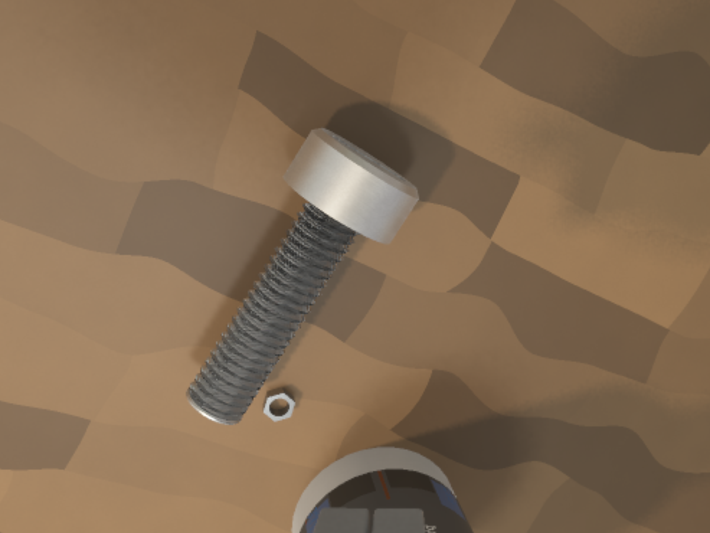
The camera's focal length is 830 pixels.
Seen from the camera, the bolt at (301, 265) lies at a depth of 25.1 cm.
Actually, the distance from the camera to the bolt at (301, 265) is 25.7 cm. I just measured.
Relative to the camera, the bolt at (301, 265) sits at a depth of 25.7 cm.
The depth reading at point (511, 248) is 29.5 cm.
